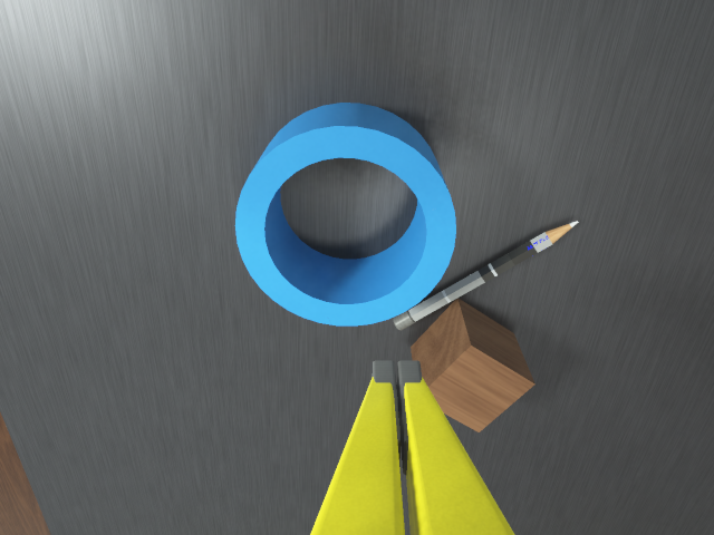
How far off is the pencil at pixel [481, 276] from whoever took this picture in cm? Its depth is about 29.1 cm.
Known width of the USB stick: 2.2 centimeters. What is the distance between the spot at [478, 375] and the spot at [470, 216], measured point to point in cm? About 8.8 cm.
